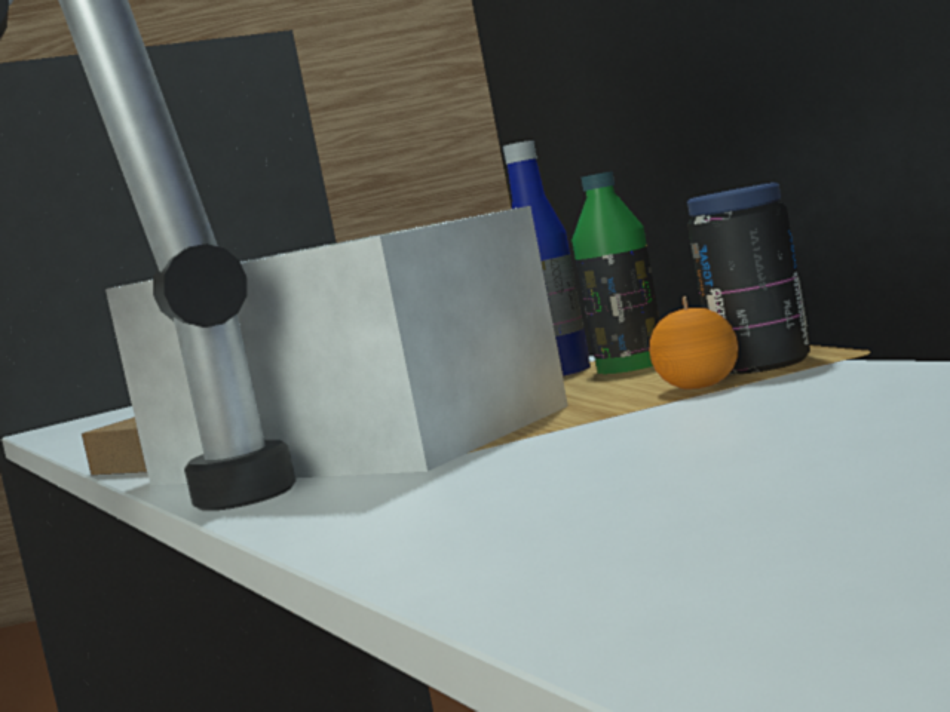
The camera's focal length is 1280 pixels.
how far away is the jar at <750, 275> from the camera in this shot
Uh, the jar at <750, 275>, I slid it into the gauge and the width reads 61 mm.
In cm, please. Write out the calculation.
True size: about 6.1 cm (given)
Endpoints: (700, 289), (796, 272)
Size in pixels = sqrt((796 - 700)^2 + (289 - 272)^2) = 97 px
Distance from the camera = focal length * true size / size in pixels = 1280 * 6.1 / 97 = 80.5 cm
